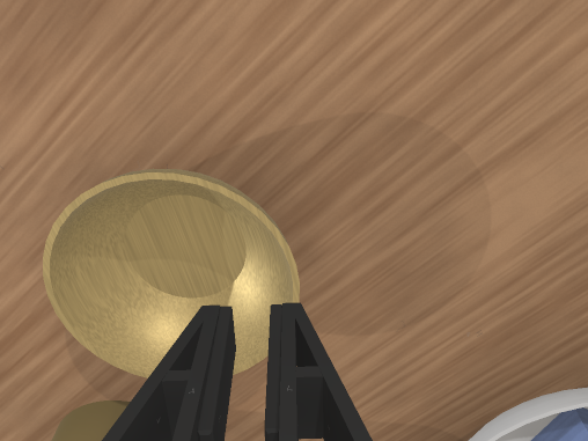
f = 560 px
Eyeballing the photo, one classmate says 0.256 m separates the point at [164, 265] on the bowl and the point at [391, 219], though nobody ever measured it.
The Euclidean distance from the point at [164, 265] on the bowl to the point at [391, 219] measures 0.116 m.
